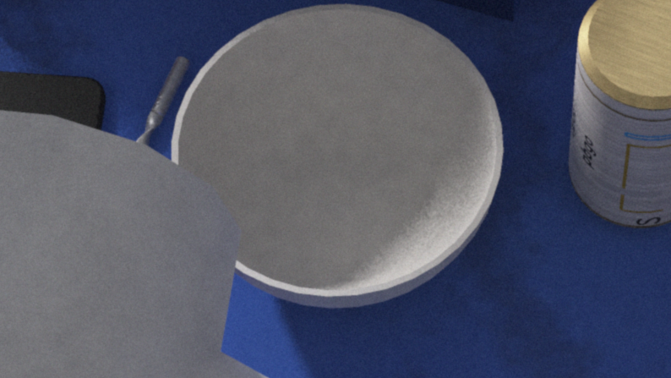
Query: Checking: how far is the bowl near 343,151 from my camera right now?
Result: About 126.8 cm
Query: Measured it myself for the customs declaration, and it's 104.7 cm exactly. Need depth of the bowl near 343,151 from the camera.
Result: 104.7 cm
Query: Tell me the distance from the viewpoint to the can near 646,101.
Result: About 94.2 cm
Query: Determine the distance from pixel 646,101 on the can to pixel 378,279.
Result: About 13.6 cm
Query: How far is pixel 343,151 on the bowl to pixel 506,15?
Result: About 9 cm
